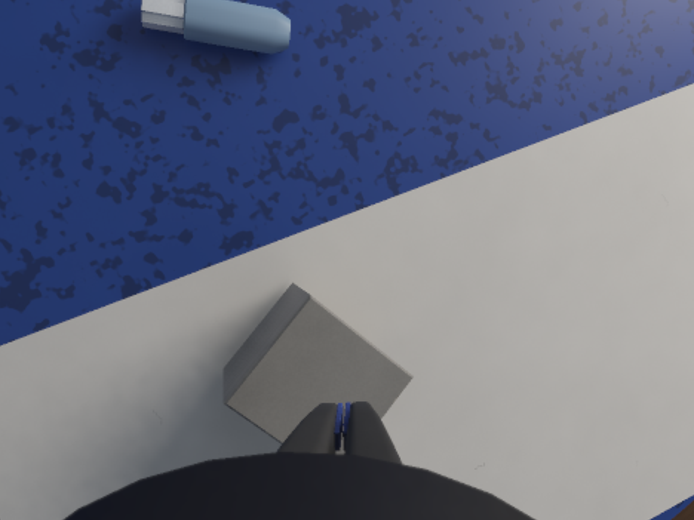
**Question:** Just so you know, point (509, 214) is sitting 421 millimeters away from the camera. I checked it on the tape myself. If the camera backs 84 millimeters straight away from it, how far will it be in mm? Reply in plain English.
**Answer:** Going by the figure you gave, it's 505 millimeters.

